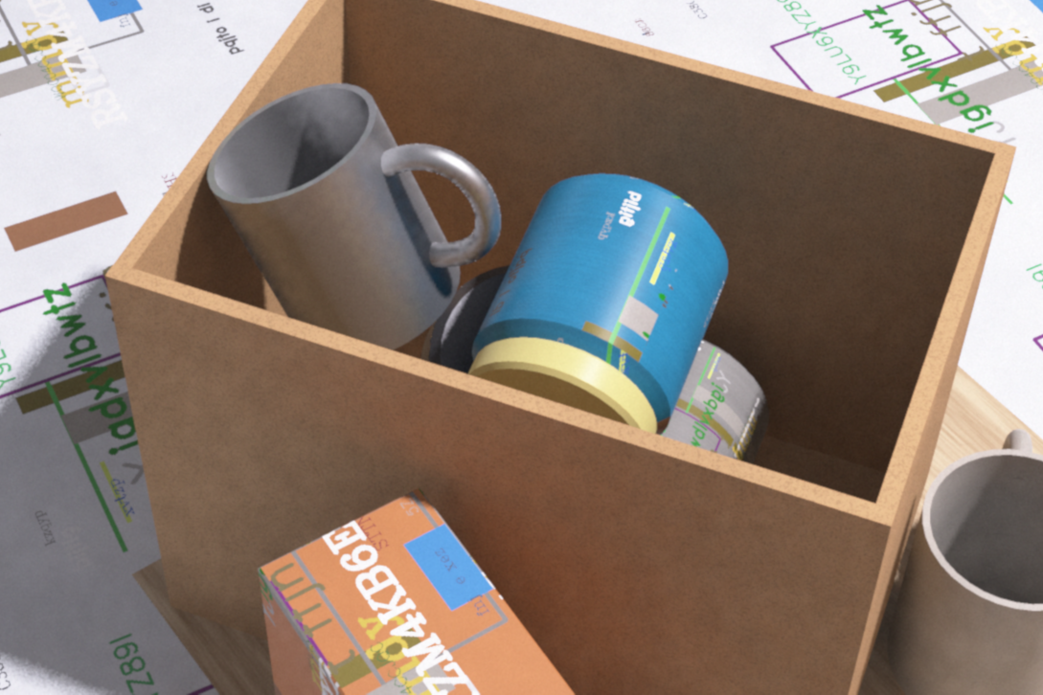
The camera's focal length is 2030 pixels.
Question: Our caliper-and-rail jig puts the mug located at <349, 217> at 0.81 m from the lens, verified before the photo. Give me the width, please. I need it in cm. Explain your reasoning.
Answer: Depth ~ 81.0 cm (your figure)
Endpoints: (233, 129), (453, 295)
Size in the image = sqrt((453 - 233)**2 + (295 - 129)**2) = 276 px
True size = depth * size in the image / focal length = 81.0 * 276 / 2030 = 11.0 cm
